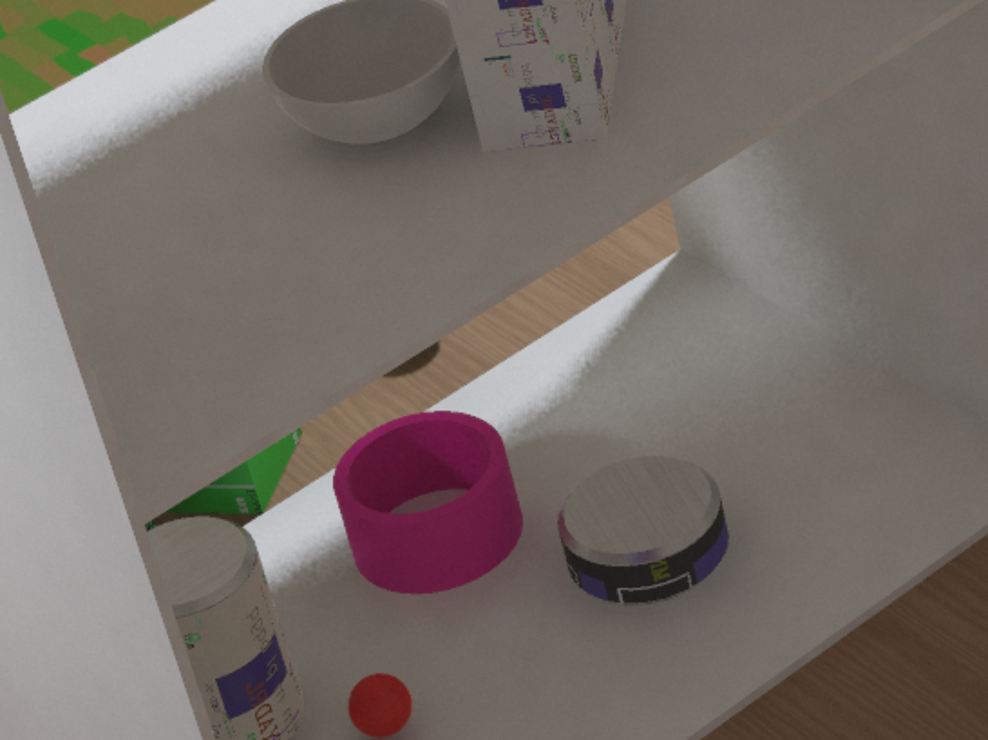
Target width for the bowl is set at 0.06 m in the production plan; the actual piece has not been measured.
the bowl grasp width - 0.09 m
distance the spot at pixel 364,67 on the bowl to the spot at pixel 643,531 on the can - 0.29 m
